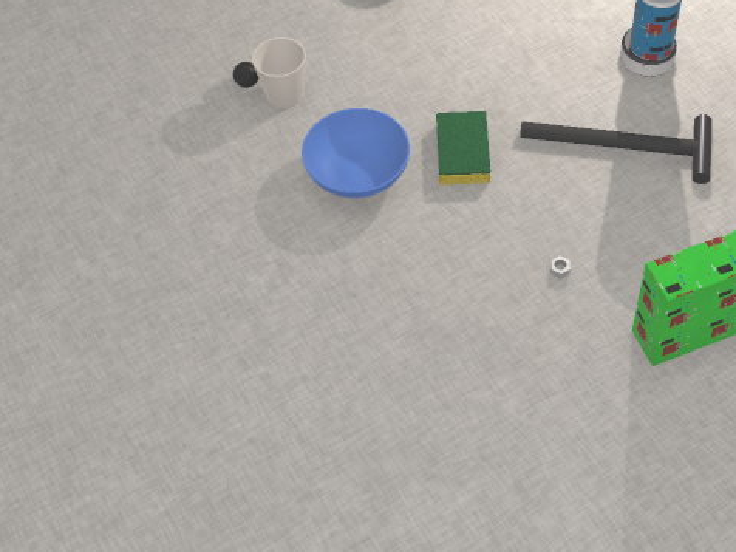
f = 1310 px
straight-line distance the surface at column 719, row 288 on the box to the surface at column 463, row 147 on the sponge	0.46m
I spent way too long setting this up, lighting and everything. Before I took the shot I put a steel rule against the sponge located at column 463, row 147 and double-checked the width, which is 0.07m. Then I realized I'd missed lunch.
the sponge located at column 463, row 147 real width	0.07m
